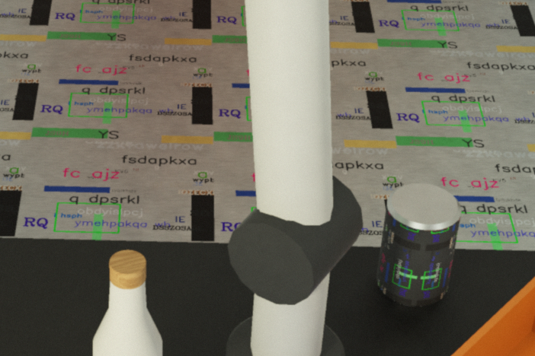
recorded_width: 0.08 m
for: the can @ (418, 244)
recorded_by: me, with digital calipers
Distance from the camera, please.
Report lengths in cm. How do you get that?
Physical size = 8.0 cm (from the question)
Edge pixels: (382, 239), (453, 250)
Apparent size = sqrt((453 - 382)^2 + (250 - 239)^2) = 72 px
Focal length: about 1440 px
Distance = focal length * physical size / apparent size = 1440 * 8.0 / 72 = 160.0 cm
